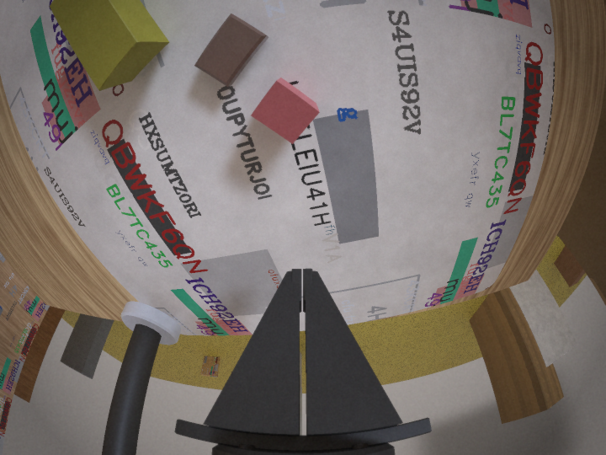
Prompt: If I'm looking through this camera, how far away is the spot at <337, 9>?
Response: 7.9 centimeters

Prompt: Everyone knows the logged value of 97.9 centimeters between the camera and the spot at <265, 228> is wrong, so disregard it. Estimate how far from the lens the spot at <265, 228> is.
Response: 16.5 centimeters

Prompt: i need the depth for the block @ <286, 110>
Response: 9.2 centimeters

